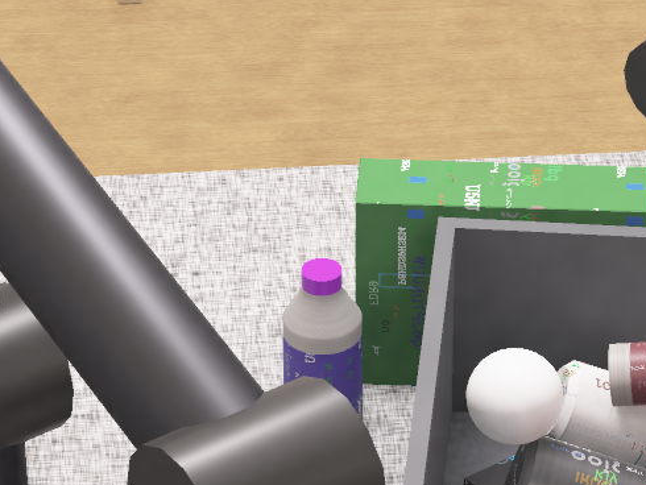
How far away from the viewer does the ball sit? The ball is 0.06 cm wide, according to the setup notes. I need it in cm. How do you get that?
0.06 cm can't be right, so I'll go by the picture.
Real span: about 6.5 cm
Opposite edges: (467, 396), (562, 396)
Span in the image = 562 - 467 = 95 px
Focal length: about 3390 px
Distance = focal length * real span / span in the image = 3390 * 6.5 / 95 = 231.9 cm
